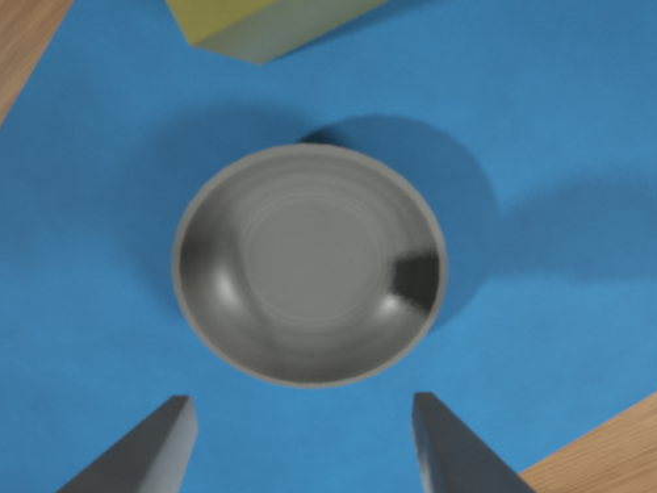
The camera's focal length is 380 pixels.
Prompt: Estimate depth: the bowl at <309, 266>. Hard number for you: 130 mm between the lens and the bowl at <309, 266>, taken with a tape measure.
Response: 130 mm

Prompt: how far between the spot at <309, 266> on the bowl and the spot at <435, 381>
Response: 76 mm

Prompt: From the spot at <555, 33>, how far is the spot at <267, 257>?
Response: 108 mm

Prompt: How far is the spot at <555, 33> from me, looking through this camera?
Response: 105 mm

